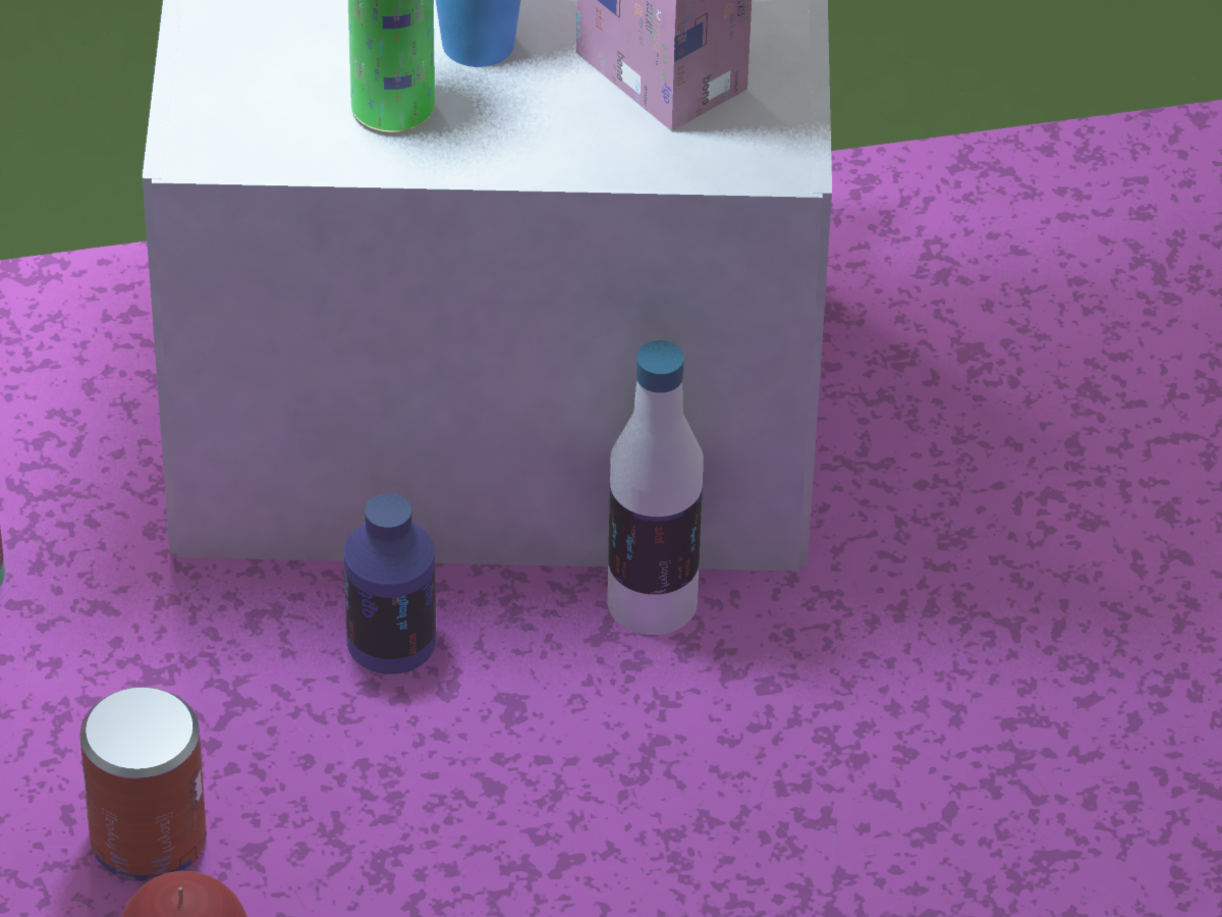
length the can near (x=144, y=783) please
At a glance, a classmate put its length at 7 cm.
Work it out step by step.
Depth ≈ 308.1 cm
Opposite edges: (136, 688), (150, 879)
Apparent size = sqrt((150 - 136)^2 + (879 - 688)^2) = 192 px
Focal length ≈ 4920 px
True size = depth * apparent size / focal length = 308.1 * 192 / 4920 = 12.0 cm
